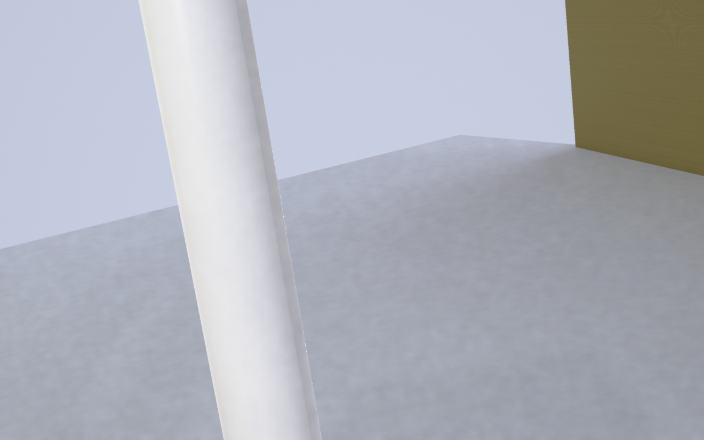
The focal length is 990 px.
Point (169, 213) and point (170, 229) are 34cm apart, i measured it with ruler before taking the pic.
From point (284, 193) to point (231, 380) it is 456.8cm.
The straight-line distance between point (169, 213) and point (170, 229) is 34cm.
